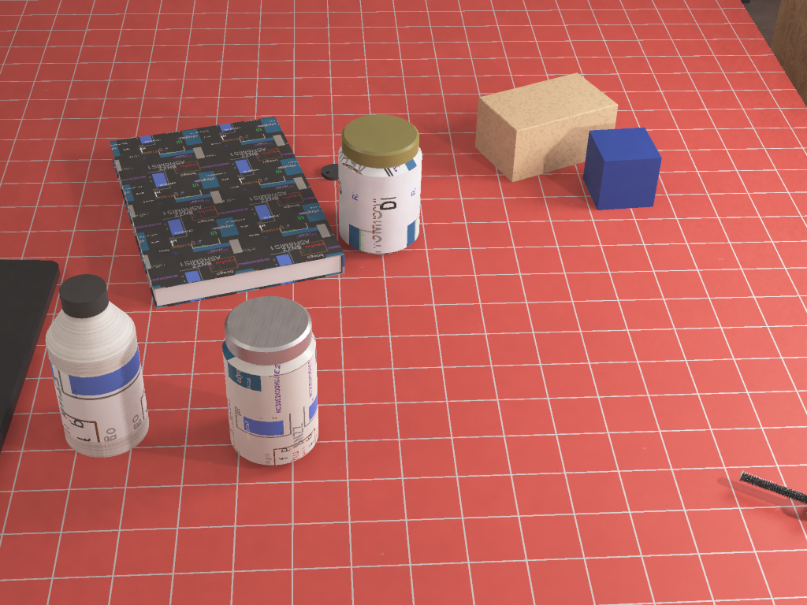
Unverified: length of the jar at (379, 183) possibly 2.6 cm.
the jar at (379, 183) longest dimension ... 11.5 cm.
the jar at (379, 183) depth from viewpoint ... 100.7 cm.
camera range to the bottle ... 82 cm.
